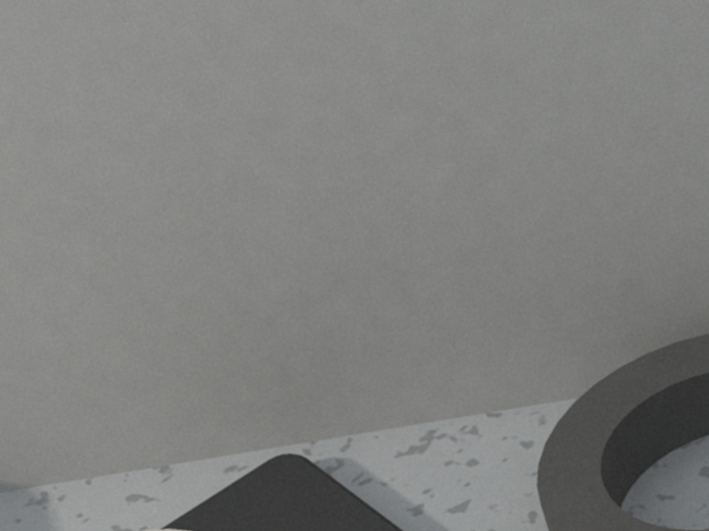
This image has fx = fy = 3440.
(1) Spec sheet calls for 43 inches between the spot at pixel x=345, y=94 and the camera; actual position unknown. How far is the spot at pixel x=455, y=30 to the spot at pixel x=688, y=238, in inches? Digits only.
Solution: 4.1
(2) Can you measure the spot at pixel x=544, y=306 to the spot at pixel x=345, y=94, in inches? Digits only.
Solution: 4
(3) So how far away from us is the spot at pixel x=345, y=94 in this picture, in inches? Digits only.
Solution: 41.6
